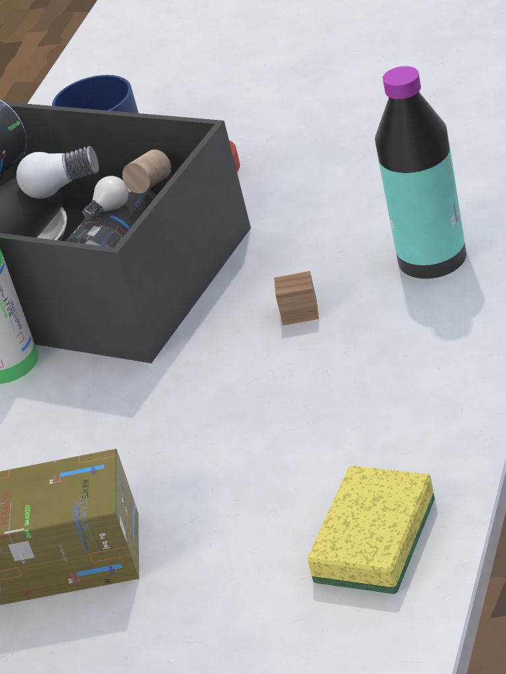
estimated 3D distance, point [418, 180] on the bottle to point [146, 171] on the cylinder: 0.26 metres
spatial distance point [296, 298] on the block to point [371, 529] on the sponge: 0.29 metres
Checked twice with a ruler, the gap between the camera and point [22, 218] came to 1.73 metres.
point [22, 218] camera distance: 1.73 metres
